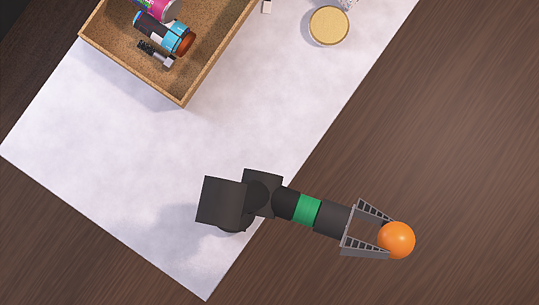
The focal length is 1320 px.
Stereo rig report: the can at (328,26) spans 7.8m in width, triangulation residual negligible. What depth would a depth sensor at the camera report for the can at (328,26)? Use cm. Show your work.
7.8m can't be right, so I'll go by the picture.
Real size: about 8.5 cm
Edges: (308, 26), (349, 26)
Size in the image = 349 - 308 = 41 px
Distance from the camera = focal length * real size / size in the image = 1320 * 8.5 / 41 = 273.7 cm
